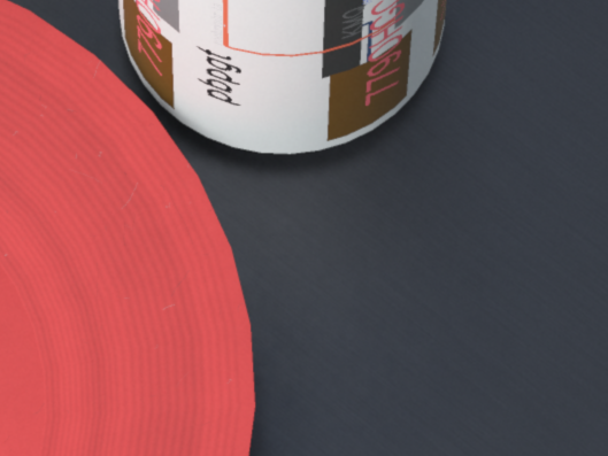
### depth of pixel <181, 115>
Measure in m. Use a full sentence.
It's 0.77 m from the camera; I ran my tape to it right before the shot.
The range from the camera to pixel <181, 115> is 0.77 m.

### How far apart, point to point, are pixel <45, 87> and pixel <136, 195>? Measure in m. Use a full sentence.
Taking depth into account, pixel <45, 87> and pixel <136, 195> are 0.026 m apart.

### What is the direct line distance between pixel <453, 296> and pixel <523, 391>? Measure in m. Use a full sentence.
From pixel <453, 296> to pixel <523, 391> it is 0.021 m.

